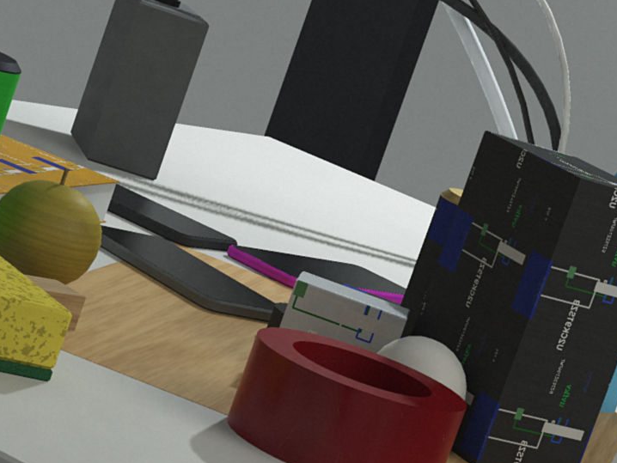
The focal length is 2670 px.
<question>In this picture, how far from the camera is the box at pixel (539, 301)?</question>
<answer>Relative to the camera, the box at pixel (539, 301) sits at a depth of 1.46 m.</answer>
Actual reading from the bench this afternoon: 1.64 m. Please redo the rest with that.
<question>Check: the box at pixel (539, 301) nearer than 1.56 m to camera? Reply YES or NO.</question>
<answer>NO</answer>
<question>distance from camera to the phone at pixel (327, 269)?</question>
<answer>Measured from the camera, the phone at pixel (327, 269) is 2.16 m away.</answer>
